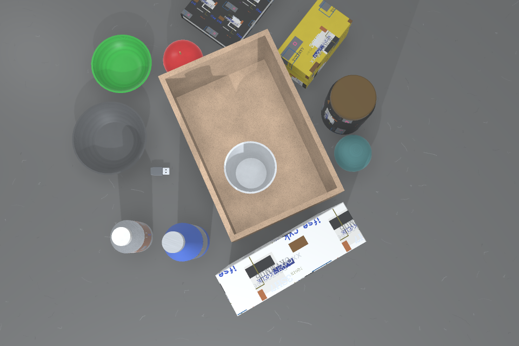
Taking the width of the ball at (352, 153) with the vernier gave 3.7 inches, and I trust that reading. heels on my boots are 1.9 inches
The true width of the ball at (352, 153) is 3.7 inches.
